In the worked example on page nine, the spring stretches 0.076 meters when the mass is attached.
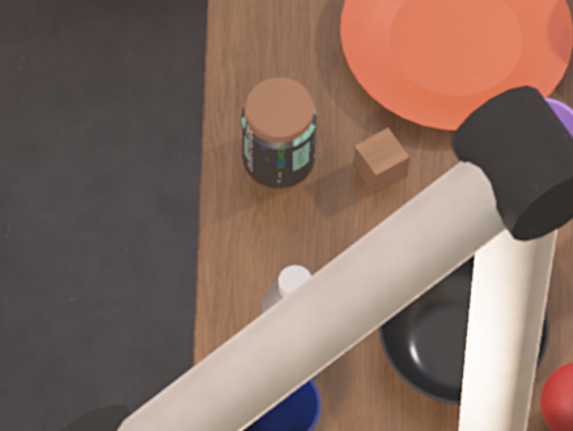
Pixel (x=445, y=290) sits 2.4 meters from the camera.
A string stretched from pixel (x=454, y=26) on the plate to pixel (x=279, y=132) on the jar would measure 0.3 meters.
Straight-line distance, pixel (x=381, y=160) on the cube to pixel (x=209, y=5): 0.3 meters.
